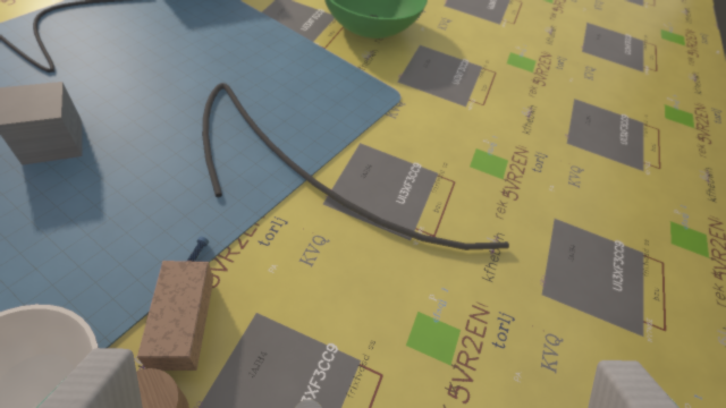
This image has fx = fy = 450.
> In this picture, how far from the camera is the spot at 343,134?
approx. 18.9 inches
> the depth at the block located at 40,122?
approx. 14.8 inches
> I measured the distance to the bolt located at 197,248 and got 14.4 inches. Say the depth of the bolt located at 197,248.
14.4 inches
